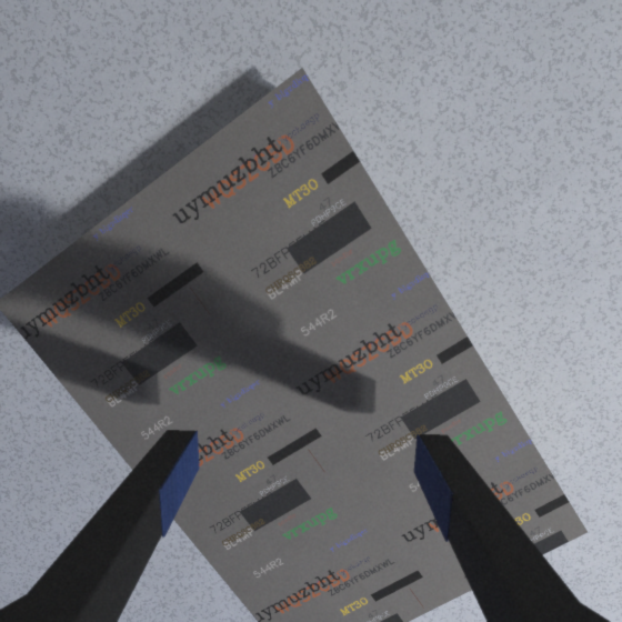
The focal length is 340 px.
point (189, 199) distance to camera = 125 millimeters.
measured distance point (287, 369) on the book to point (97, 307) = 78 millimeters.
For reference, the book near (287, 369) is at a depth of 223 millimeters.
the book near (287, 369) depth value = 223 millimeters.
